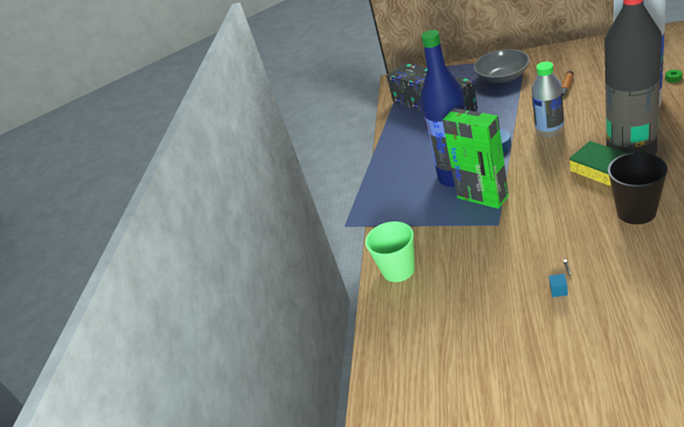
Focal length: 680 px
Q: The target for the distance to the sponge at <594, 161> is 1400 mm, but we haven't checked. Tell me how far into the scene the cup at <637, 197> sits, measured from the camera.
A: Relative to the camera, the cup at <637, 197> sits at a depth of 1056 mm.
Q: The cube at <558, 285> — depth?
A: Measured from the camera, the cube at <558, 285> is 1017 mm away.
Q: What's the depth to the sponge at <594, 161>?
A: The distance from the camera to the sponge at <594, 161> is 1201 mm.
